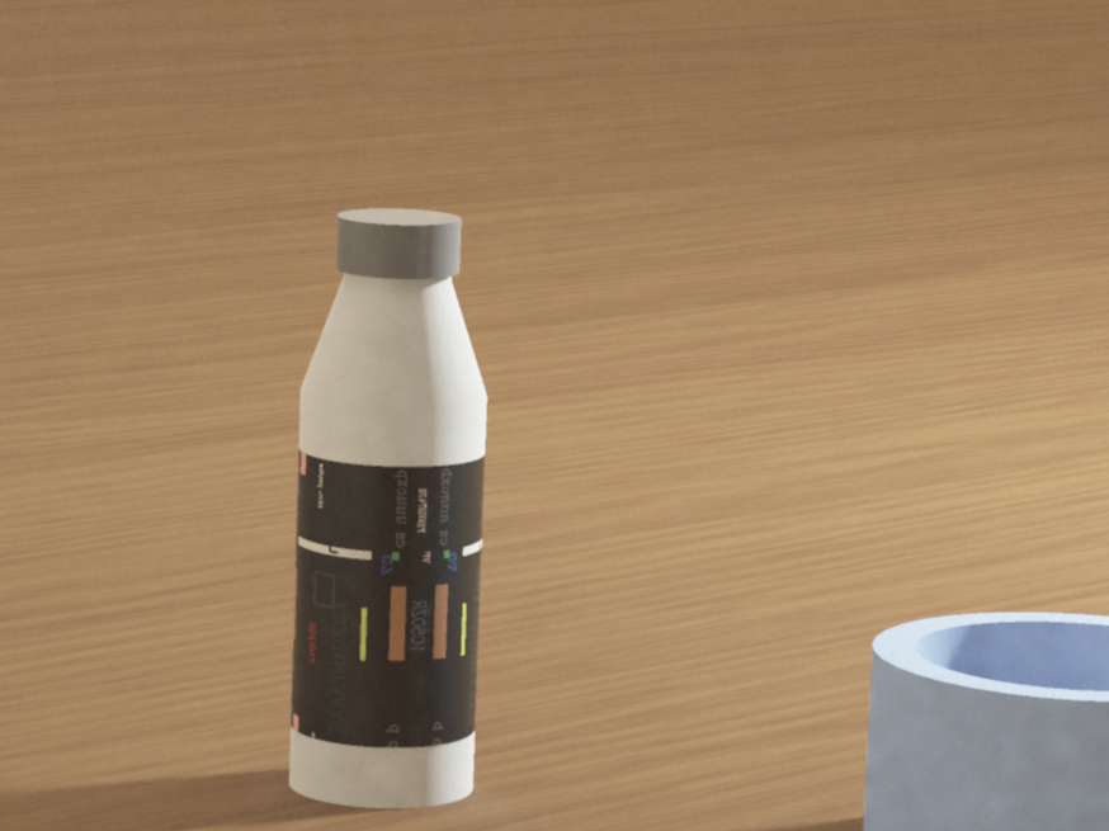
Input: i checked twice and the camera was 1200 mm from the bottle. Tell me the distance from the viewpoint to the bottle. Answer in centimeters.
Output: 120 centimetres
